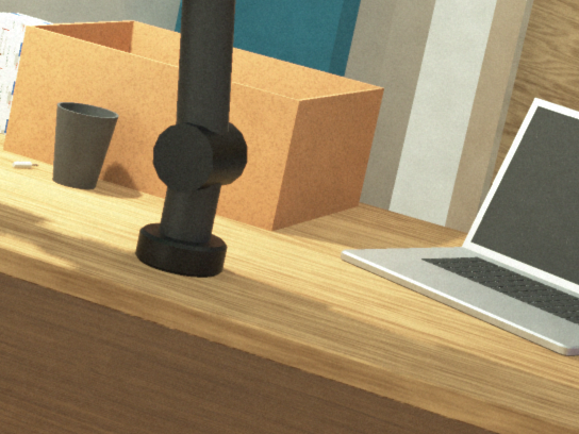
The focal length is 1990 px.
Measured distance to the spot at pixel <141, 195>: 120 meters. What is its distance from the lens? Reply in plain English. It looks closer to 2.55 meters, so I'd double-check that 120 meters.
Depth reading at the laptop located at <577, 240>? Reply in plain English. I'd estimate 2.5 meters.
